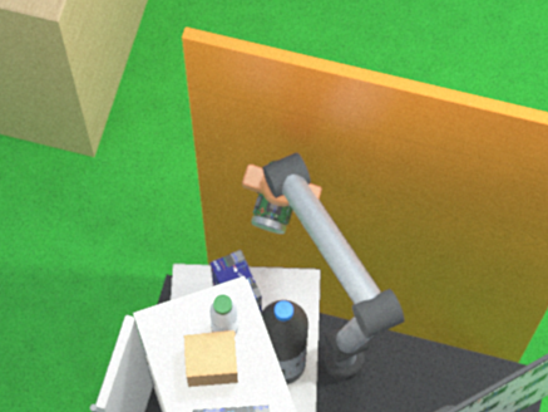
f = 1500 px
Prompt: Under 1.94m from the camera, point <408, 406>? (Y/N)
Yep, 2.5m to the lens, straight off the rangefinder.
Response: N.

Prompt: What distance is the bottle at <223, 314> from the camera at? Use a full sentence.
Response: The bottle at <223, 314> sits 2.07m from the camera.

